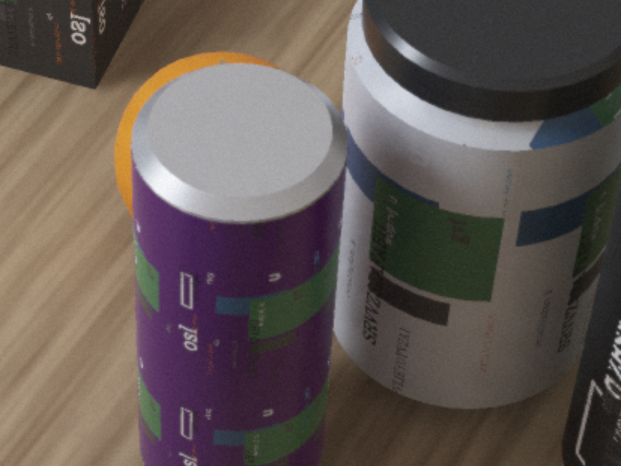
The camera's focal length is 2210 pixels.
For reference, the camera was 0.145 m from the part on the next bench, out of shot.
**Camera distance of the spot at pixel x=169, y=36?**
Approx. 0.75 m

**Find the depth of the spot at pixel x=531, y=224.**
Approx. 0.586 m

